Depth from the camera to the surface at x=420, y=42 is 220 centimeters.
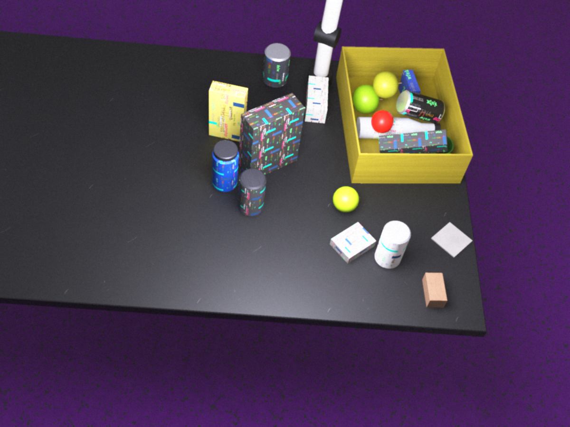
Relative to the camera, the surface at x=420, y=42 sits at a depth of 220 centimeters.
